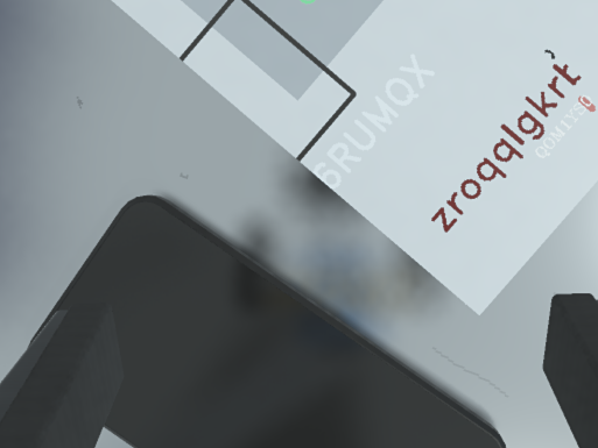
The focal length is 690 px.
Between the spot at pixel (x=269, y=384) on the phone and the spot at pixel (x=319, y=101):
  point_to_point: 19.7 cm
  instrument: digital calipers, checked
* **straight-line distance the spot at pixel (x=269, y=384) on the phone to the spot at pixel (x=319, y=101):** 19.7 cm
